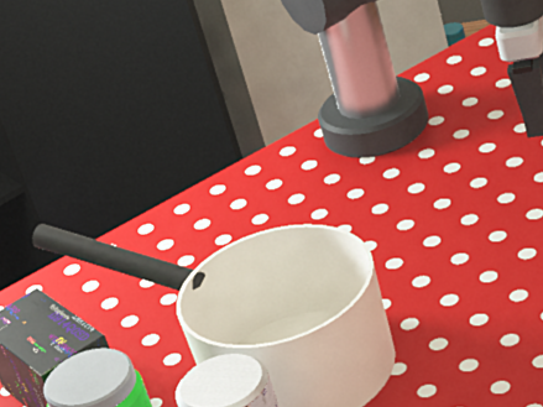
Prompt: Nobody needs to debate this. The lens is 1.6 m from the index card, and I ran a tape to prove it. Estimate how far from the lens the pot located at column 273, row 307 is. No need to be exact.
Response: 1.6 m.

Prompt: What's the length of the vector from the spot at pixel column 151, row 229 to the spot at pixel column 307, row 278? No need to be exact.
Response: 0.3 m.

